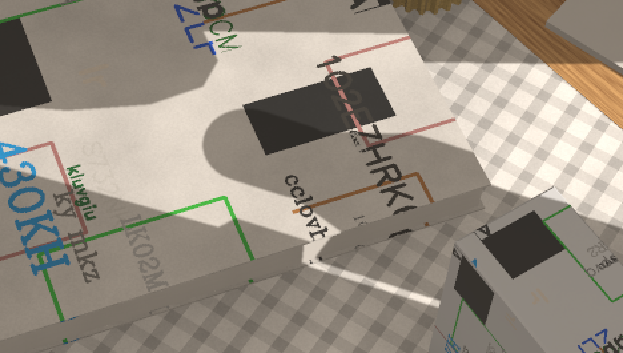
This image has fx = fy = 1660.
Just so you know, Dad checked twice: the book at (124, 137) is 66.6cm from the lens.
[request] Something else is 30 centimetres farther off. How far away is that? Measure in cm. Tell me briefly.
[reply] It works out to 96.6 centimetres.
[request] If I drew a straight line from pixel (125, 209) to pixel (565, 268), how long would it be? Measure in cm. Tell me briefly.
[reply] It comes to 18.6 centimetres.
